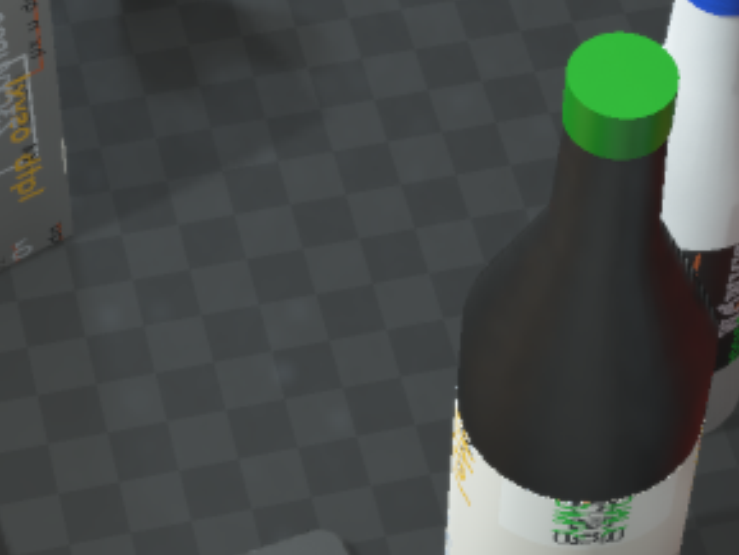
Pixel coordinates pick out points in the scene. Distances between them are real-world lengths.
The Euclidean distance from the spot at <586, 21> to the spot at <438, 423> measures 204 mm.
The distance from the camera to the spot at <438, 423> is 1090 mm.
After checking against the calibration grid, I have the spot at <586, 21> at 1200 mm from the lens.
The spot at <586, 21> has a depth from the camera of 1200 mm.
